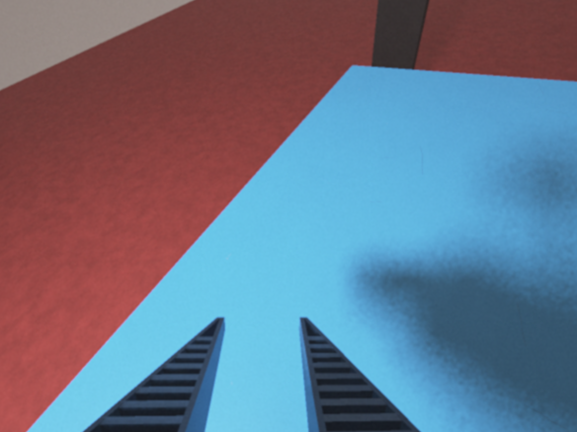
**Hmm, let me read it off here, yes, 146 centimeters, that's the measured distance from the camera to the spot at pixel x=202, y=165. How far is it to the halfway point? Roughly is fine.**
73 centimeters

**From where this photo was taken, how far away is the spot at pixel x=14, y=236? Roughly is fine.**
129 centimeters

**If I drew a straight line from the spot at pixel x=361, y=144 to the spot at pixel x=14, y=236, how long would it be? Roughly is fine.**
179 centimeters

